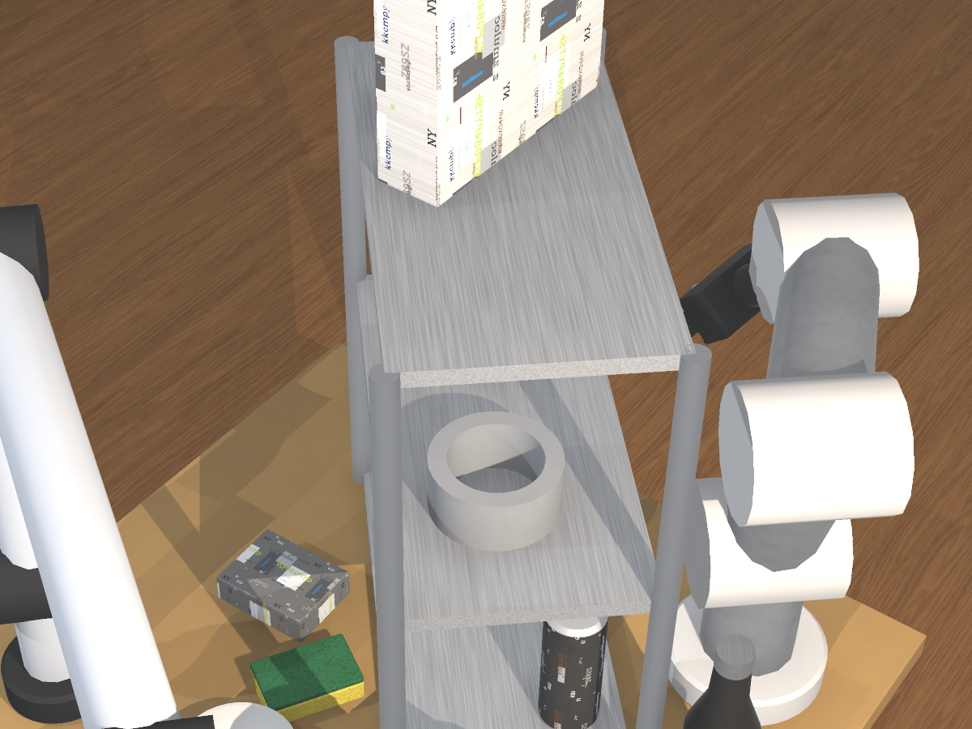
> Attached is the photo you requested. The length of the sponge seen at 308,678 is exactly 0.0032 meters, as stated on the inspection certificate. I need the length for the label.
I think there's been a mix-up: it looks like 0.09 meters, not 0.0032 meters.
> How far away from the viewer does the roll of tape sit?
1.33 meters.
